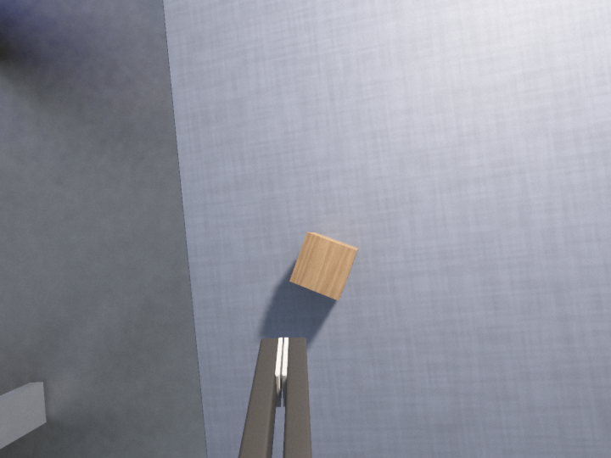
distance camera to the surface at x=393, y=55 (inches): 13.5
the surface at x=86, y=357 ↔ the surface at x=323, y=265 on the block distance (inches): 57.2
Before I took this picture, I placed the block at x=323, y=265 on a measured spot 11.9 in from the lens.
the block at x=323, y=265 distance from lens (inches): 11.9
